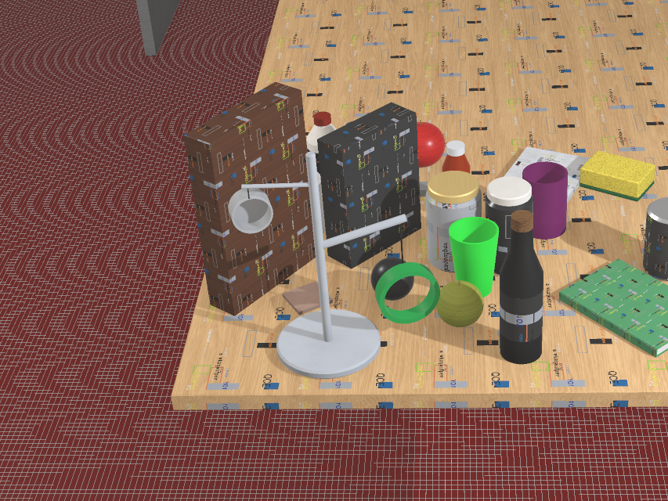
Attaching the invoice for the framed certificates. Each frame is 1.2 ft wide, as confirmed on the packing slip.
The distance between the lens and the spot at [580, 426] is 9.6 ft.
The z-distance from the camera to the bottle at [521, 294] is 5.7 ft.
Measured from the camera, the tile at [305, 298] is 6.5 ft away.
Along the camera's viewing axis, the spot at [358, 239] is 6.6 ft out.
